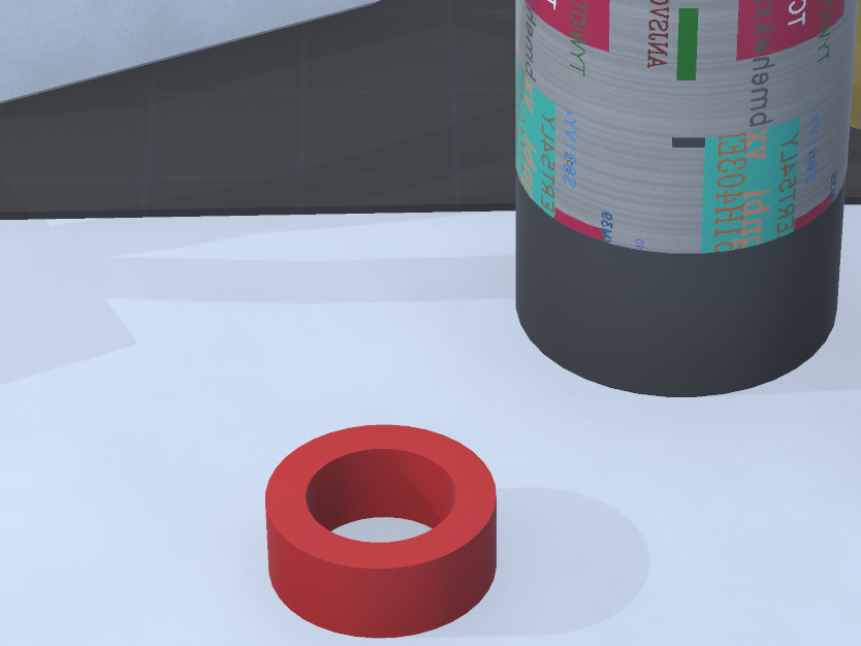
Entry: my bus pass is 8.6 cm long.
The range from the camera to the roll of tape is 77.3 cm.
